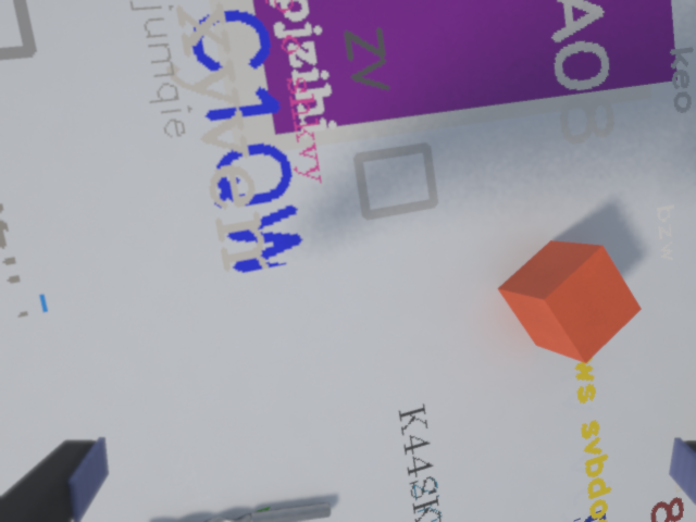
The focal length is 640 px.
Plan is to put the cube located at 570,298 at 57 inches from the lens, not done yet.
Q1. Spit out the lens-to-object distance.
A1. approx. 7.9 inches

